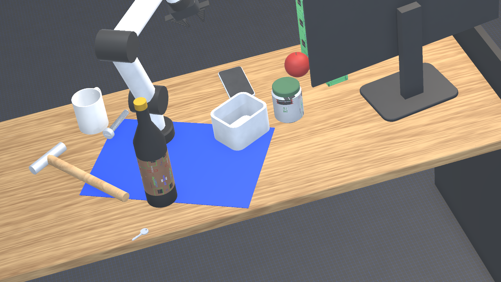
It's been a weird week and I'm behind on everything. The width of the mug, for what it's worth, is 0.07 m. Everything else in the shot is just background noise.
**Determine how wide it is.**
0.07 m

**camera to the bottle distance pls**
2.37 m

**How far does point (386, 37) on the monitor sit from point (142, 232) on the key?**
0.7 m

